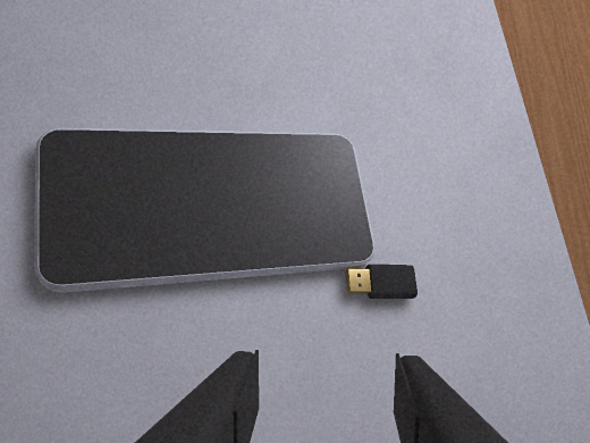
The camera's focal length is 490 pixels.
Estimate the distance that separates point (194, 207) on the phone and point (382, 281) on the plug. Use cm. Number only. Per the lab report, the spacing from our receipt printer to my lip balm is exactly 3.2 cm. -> 10.2
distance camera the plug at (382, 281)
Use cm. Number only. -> 25.4
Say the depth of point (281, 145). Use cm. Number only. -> 26.5
